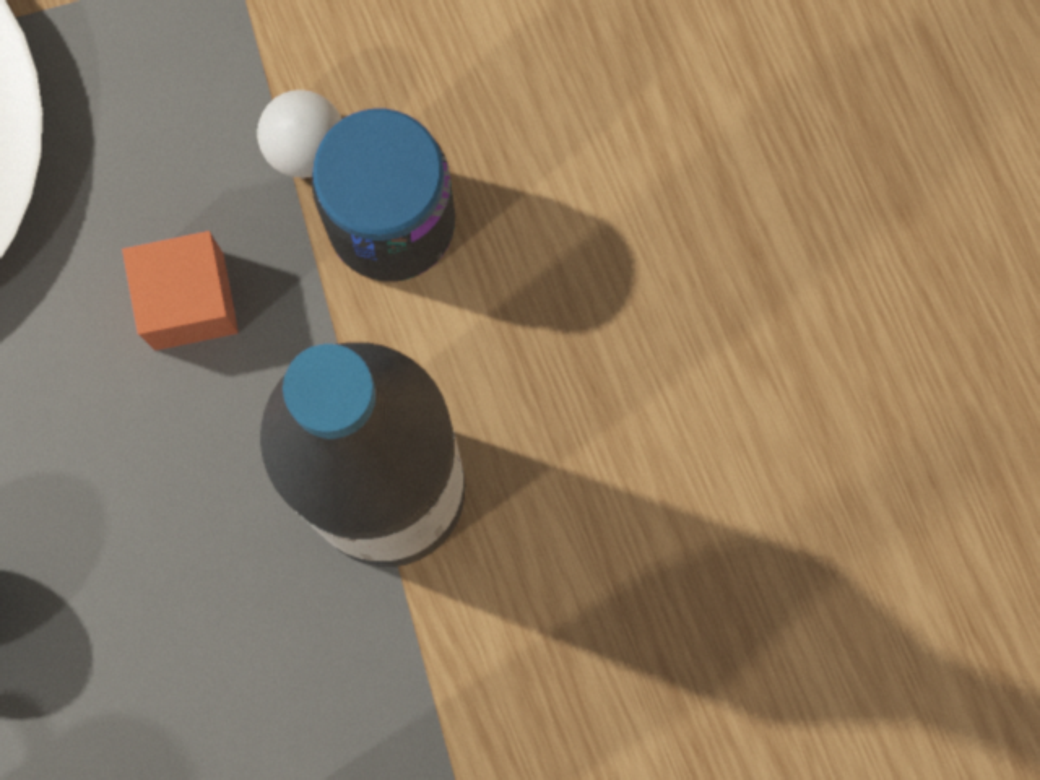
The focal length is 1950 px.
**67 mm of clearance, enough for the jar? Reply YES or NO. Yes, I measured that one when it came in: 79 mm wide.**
NO

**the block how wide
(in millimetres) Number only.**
59

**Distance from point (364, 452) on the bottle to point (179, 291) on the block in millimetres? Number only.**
314

